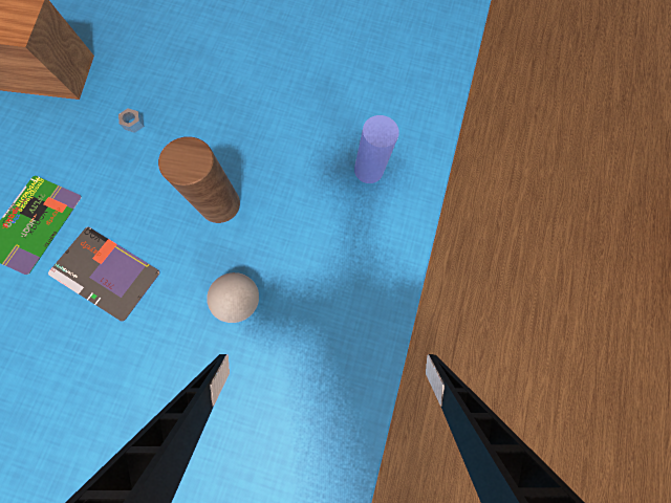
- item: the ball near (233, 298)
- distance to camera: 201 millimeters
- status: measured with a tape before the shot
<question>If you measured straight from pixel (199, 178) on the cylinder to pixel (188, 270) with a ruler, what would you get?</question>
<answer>82 millimeters</answer>
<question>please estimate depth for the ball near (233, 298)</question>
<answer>201 millimeters from the camera.</answer>
